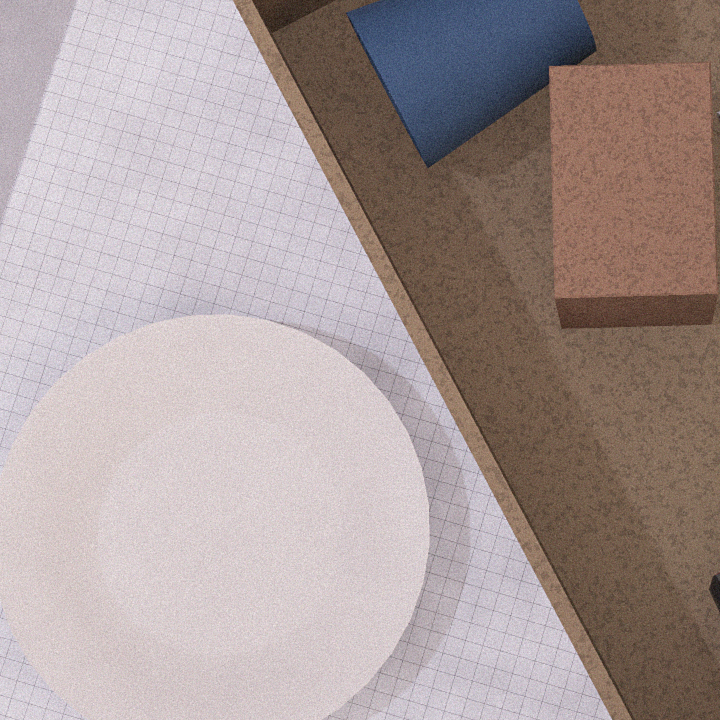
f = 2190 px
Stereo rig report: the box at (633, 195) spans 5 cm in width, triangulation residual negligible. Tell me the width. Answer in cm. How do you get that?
True size ≈ 5.0 cm (given)
There's nothing to calculate: the width is 5.0 cm.
